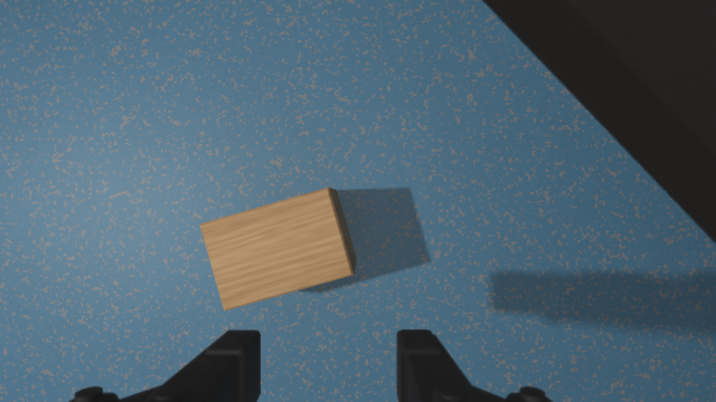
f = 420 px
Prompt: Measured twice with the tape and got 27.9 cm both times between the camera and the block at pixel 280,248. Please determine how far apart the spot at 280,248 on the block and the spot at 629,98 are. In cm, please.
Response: 106

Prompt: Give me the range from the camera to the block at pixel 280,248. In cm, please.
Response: 27.9

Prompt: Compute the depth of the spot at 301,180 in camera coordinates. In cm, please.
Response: 35.8

